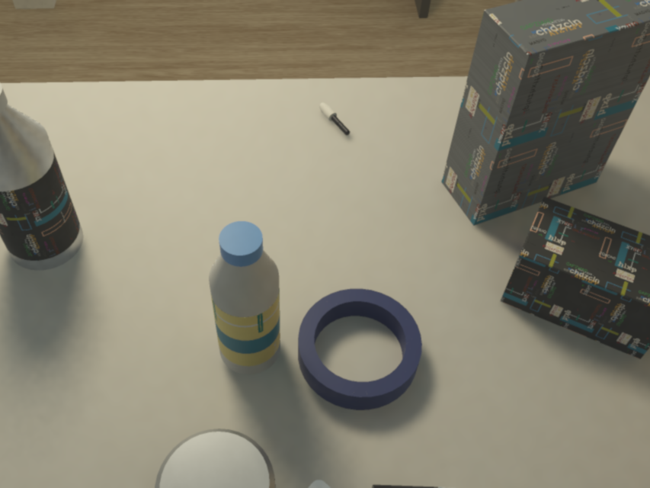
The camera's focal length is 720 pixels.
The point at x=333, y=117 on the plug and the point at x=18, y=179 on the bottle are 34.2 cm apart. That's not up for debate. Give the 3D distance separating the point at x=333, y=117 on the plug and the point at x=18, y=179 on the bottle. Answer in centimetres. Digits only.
34.2
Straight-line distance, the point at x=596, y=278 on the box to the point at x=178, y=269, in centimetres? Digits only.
36.1
